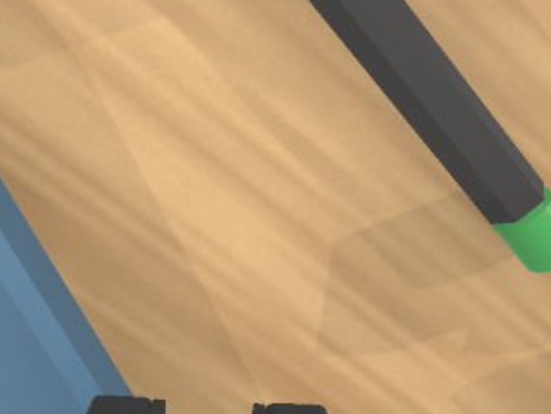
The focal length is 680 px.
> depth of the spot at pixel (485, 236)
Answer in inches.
4.6 inches
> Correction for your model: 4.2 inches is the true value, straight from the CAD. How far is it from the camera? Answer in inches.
4.2 inches
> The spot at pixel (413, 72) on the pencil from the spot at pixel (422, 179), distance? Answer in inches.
0.8 inches
